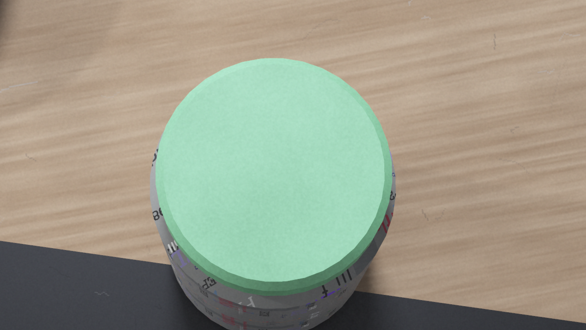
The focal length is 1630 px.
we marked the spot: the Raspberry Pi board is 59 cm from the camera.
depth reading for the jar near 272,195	39 cm.
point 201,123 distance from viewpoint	39 cm.
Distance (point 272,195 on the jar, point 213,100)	3 cm.
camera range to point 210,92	39 cm.
